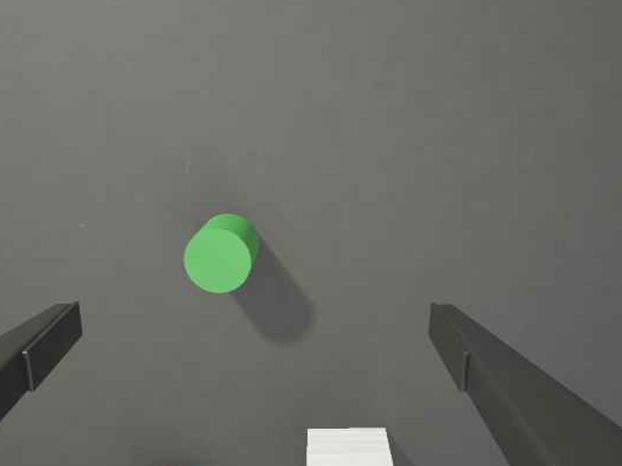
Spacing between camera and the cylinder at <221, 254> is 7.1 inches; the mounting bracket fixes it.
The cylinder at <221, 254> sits 7.1 inches from the camera.
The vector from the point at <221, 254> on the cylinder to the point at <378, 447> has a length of 4.4 inches.
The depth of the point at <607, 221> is 7.9 inches.
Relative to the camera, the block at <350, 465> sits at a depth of 8.1 inches.
